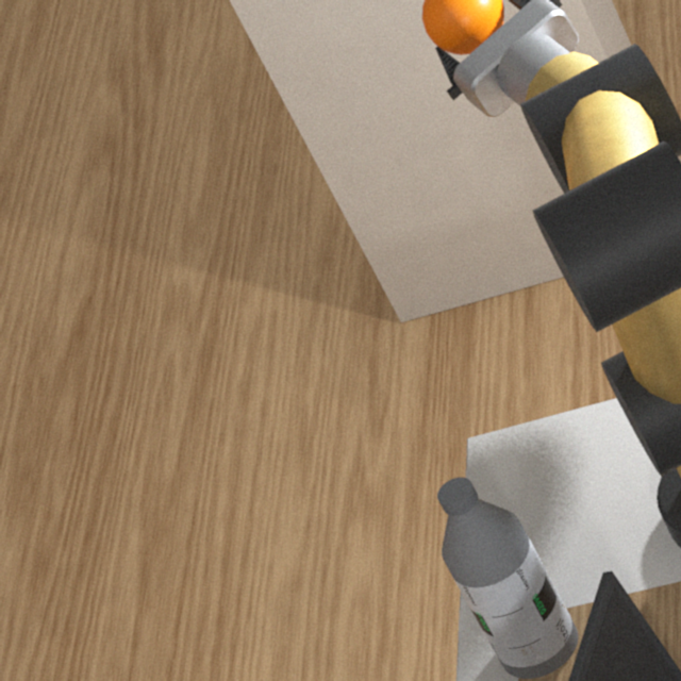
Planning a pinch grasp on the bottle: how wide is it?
0.07 meters.
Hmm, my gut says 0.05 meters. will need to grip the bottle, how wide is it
0.07 meters.
